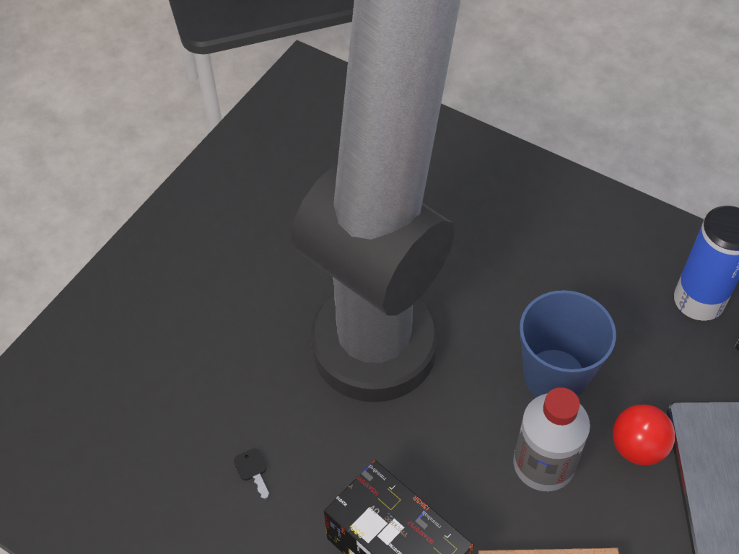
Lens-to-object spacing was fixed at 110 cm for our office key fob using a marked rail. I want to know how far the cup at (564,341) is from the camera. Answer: 106.6 cm.
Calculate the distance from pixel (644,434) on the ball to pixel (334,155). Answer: 48.6 cm.
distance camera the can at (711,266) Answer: 102.2 cm.
